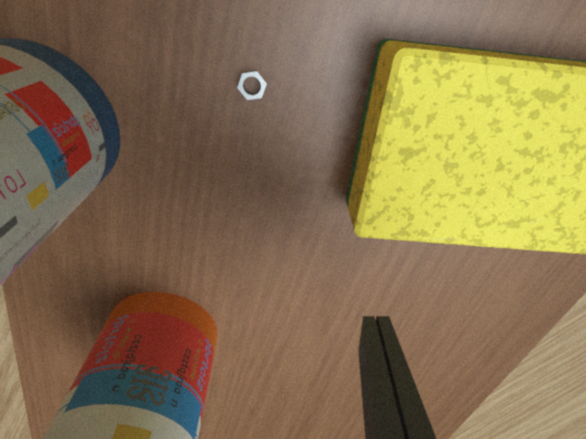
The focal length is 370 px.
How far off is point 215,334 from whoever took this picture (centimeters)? Approx. 21.1cm
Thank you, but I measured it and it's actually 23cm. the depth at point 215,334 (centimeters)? 23cm
